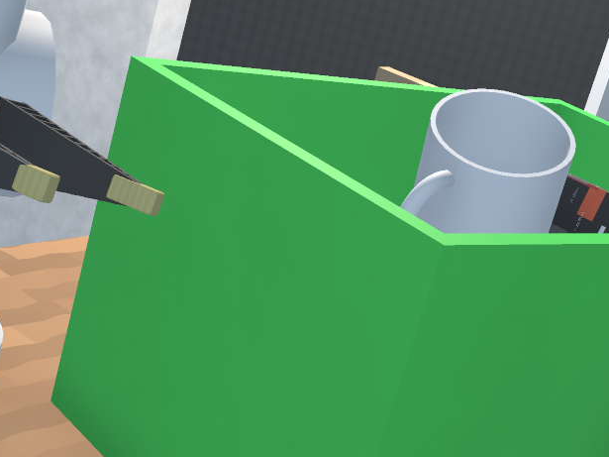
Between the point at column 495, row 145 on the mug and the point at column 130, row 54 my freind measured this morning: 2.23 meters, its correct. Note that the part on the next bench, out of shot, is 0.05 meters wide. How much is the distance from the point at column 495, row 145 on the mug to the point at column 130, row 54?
2.23 meters
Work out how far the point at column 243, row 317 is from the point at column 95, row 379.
about 0.19 meters
